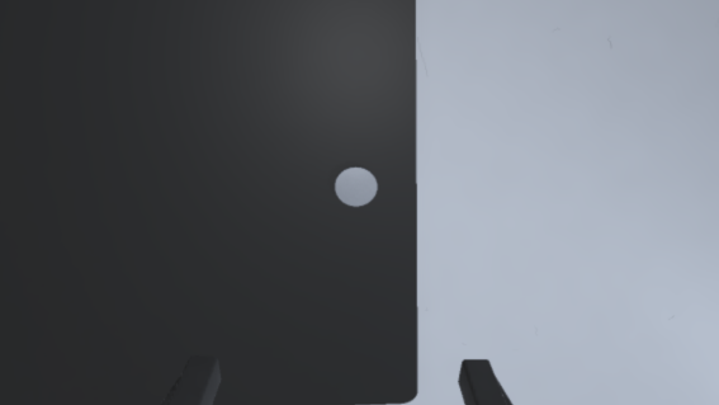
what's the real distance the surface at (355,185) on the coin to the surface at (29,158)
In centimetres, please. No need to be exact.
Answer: Approx. 17 centimetres.
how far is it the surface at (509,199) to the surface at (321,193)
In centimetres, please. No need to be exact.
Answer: Approx. 10 centimetres.
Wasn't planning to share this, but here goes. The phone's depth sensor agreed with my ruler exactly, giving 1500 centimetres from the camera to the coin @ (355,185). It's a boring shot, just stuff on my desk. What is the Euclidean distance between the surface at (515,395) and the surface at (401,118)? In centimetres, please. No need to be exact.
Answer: Approx. 21 centimetres.
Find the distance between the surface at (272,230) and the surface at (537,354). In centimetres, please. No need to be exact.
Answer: Approx. 19 centimetres.
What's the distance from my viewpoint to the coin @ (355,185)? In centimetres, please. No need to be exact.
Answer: 1500 centimetres can't be right. It looks like about 22 centimetres.
